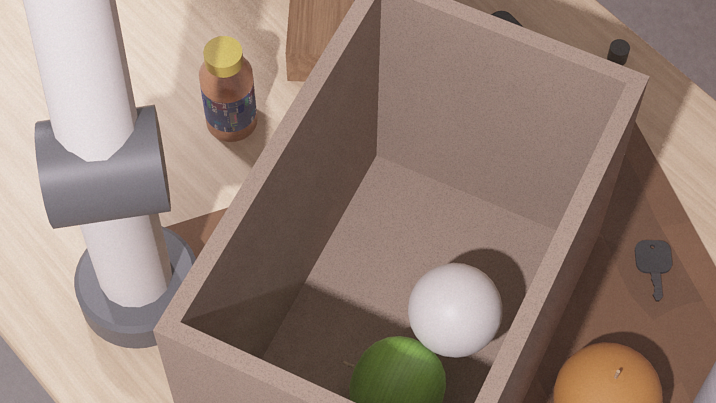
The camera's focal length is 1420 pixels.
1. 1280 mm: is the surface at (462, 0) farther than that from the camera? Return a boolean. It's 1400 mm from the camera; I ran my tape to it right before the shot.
True.
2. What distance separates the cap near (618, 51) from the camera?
Roughly 1347 mm.
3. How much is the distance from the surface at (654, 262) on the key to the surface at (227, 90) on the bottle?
Roughly 404 mm.
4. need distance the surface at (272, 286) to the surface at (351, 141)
Roughly 145 mm.
